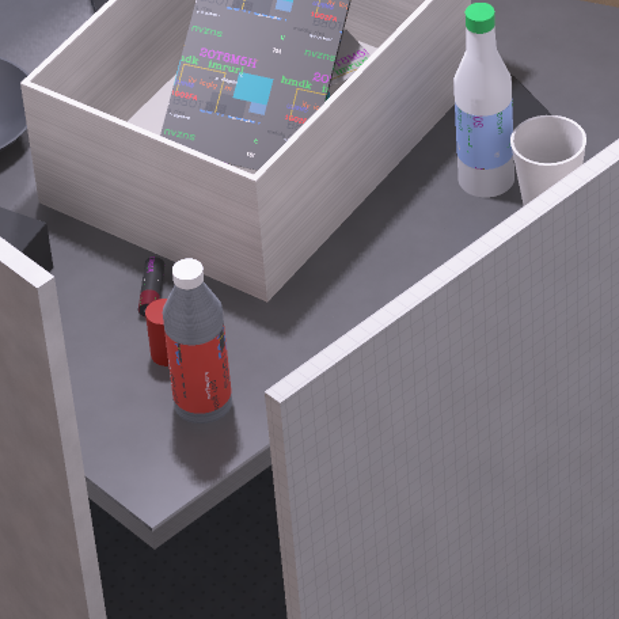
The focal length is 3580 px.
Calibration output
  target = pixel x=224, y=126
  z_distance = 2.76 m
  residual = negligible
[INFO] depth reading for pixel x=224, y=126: 2.76 m
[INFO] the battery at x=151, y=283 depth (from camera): 2.71 m
